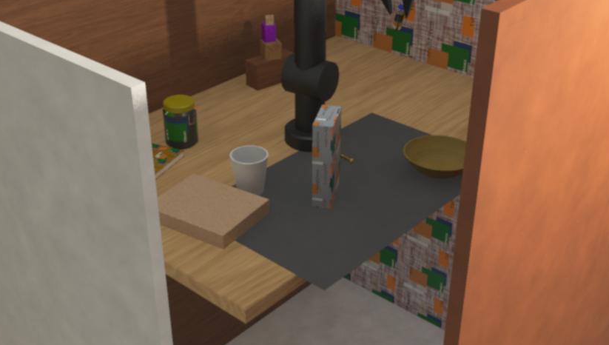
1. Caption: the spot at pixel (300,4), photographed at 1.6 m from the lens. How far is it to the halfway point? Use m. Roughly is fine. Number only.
0.8
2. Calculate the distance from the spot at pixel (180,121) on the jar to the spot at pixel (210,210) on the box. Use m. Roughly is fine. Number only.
0.3
